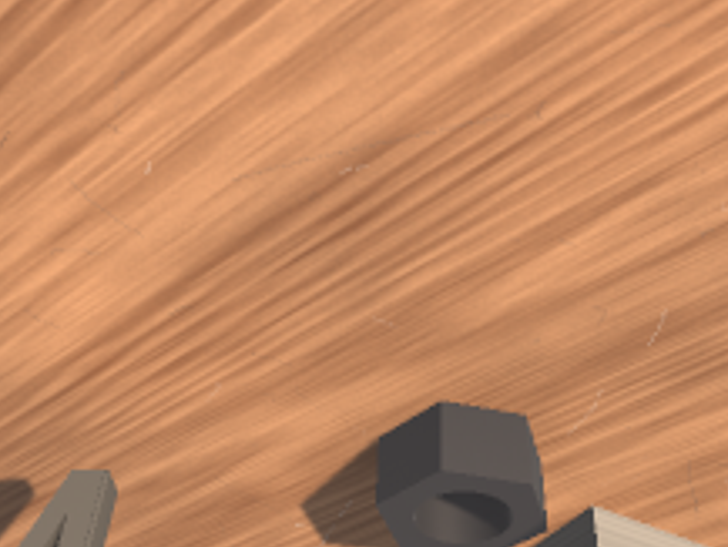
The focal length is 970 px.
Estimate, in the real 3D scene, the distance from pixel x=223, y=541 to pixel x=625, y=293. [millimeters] 100 millimetres
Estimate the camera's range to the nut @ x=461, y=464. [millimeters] 150 millimetres
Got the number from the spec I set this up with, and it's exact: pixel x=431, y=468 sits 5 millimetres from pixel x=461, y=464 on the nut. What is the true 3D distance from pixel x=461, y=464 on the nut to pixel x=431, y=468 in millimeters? 5 millimetres
